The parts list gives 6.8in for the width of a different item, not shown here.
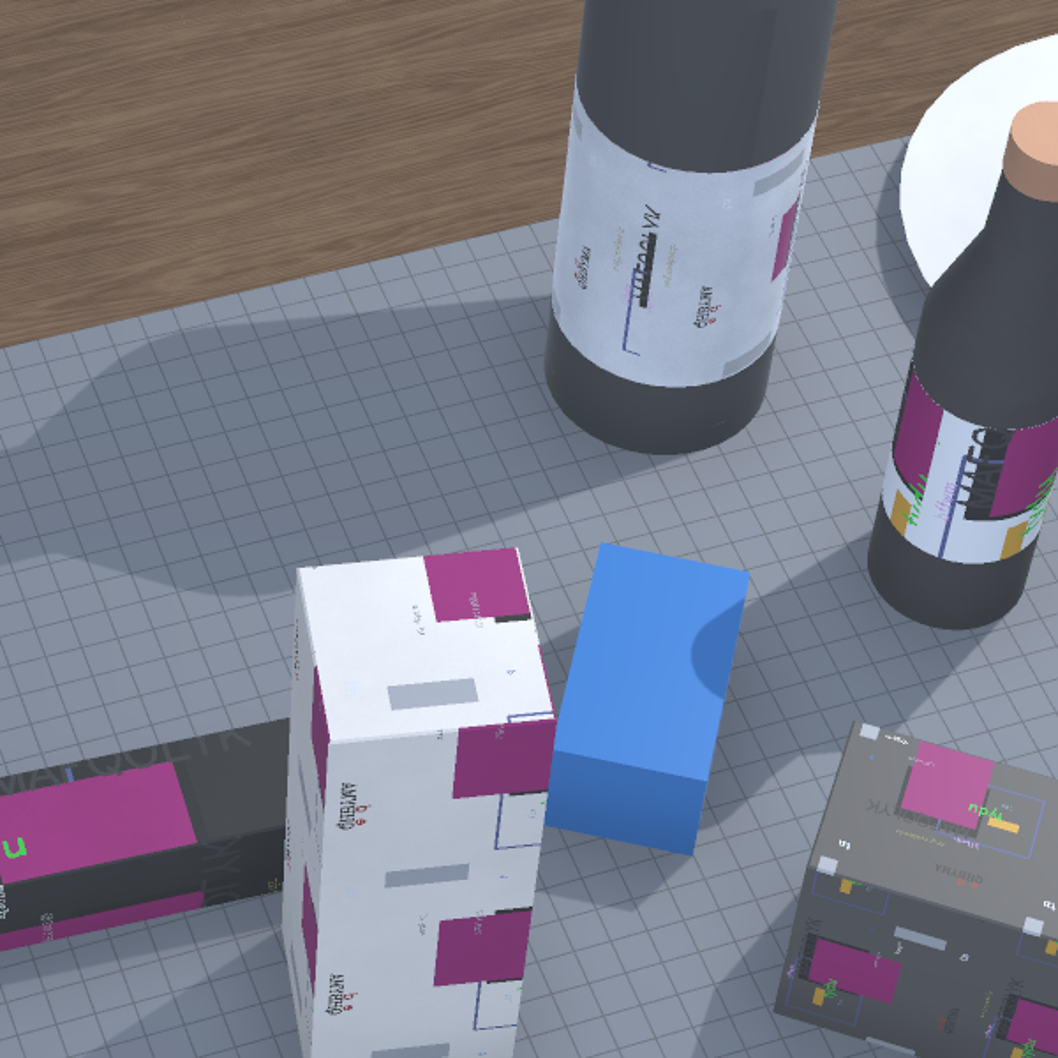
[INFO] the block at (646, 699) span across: 2.1in
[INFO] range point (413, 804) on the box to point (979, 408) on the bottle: 11.3in
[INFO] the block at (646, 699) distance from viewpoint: 53.1in
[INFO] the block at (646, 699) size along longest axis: 4.1in
